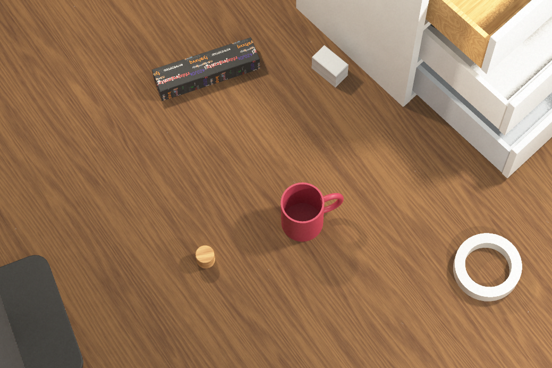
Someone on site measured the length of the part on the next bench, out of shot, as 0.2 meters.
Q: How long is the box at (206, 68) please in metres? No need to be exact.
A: 0.2 meters
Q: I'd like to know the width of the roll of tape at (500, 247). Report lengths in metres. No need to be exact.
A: 0.1 meters
